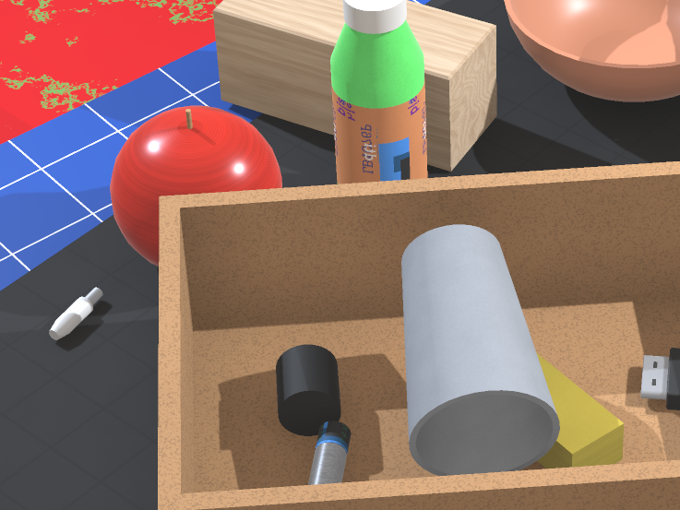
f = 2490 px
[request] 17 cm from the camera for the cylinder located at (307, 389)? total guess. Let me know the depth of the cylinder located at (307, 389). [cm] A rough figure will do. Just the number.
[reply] 111
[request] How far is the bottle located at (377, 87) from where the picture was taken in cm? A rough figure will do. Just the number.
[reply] 118
